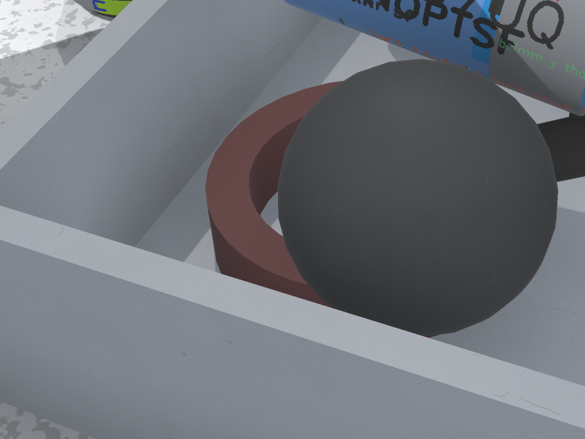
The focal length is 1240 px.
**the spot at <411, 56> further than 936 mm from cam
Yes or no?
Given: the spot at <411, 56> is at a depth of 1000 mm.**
yes

